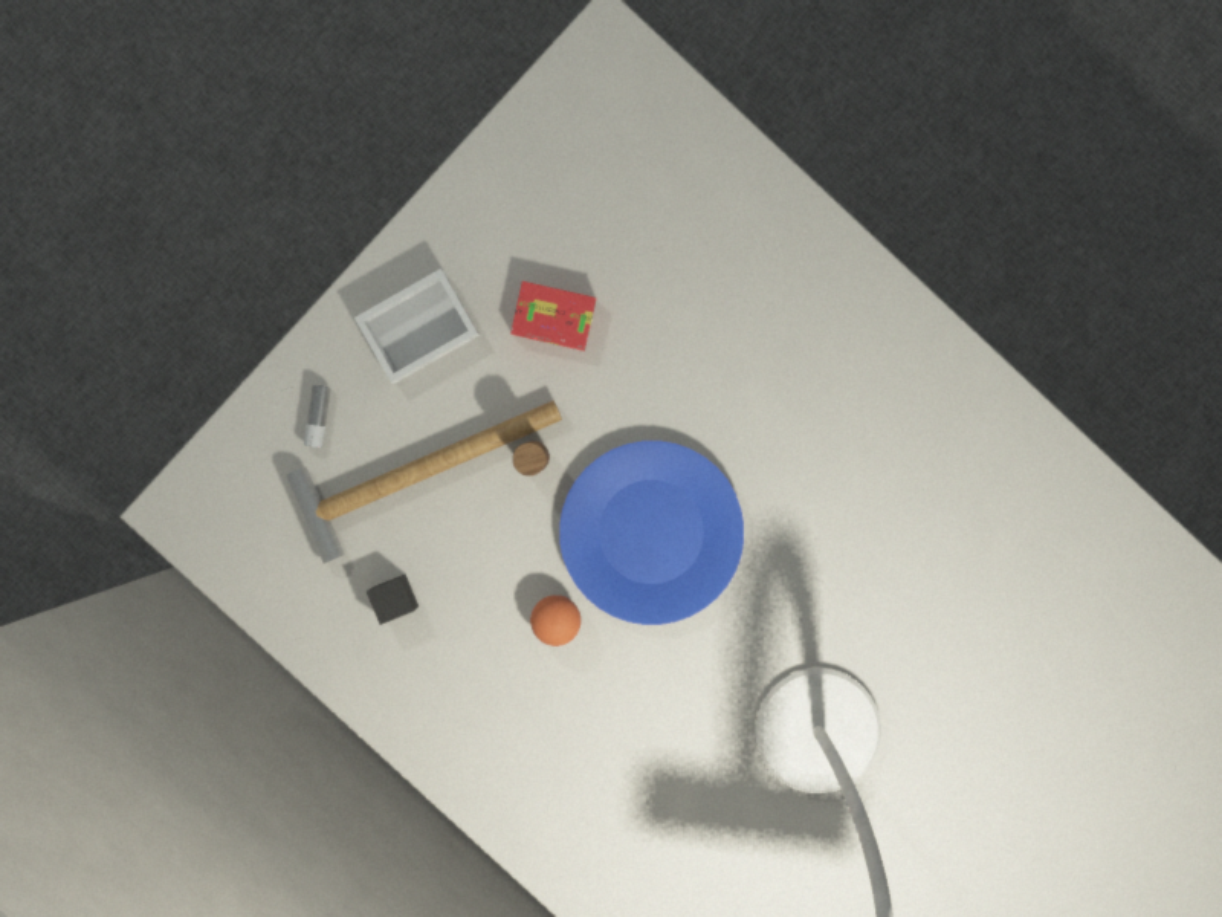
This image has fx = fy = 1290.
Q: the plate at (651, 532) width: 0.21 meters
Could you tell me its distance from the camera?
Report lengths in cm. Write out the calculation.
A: True size ~ 21.0 cm (as stated)
Opposite edges: (559, 532), (743, 532)
Size in the image = 743 - 559 = 184 px
Depth = focal length * true size / size in the image = 1290 * 21.0 / 184 = 147.2 cm
